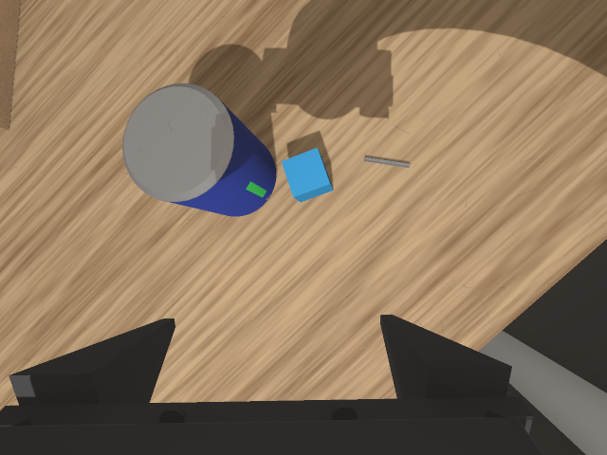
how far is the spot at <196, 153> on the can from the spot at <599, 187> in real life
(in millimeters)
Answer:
Just about 296 mm.
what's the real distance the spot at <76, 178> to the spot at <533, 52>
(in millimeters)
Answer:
My estimate is 428 mm.
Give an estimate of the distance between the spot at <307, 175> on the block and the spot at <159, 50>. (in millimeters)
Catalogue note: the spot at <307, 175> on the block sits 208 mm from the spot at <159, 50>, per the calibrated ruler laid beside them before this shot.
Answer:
208 mm, as you mentioned.
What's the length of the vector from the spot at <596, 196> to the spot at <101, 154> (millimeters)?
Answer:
439 mm
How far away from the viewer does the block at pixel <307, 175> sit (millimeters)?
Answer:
The depth is 278 mm.
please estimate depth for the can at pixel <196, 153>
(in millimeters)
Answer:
That's 208 mm.
